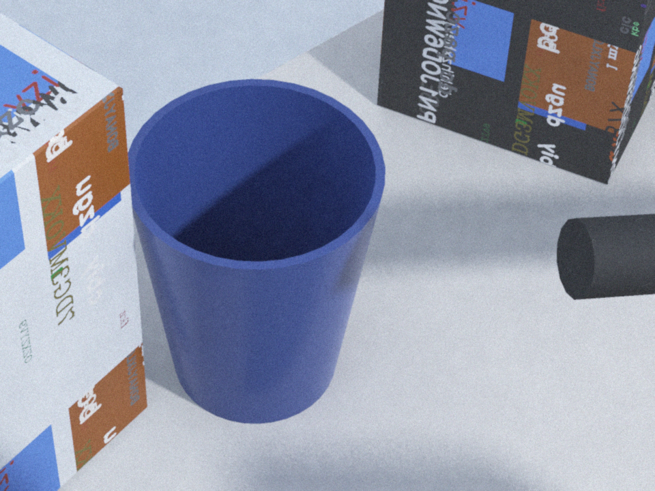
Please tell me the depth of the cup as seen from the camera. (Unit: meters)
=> Approx. 0.608 metres.
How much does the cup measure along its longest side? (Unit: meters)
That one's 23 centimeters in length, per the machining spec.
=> 0.23 metres.
